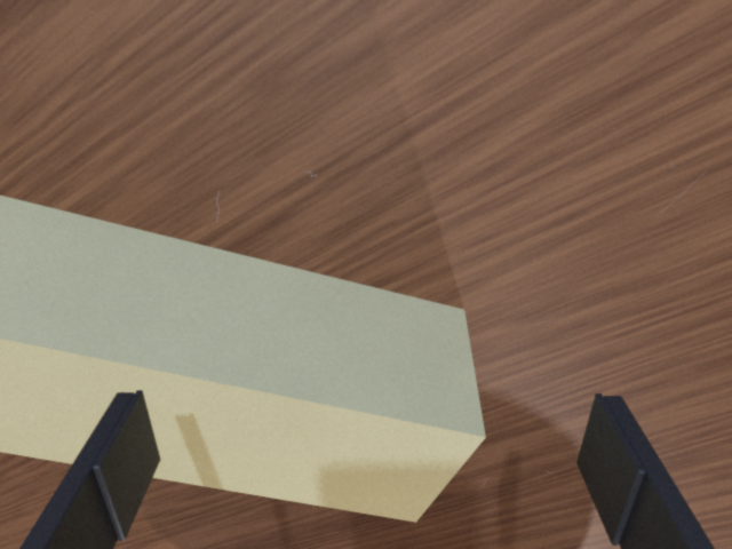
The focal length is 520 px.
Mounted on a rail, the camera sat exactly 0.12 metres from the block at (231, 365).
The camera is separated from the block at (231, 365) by 0.12 metres.
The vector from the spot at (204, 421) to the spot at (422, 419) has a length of 0.05 metres.
